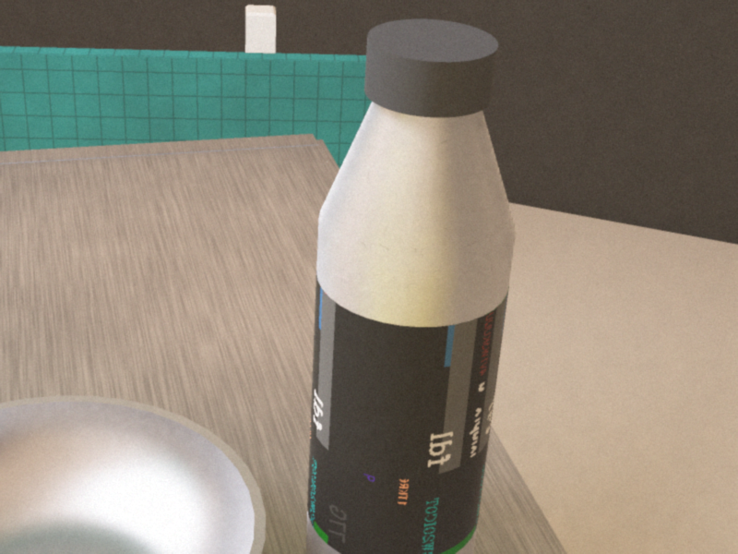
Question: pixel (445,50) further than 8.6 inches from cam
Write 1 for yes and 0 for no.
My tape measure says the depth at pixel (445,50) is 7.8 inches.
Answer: 0

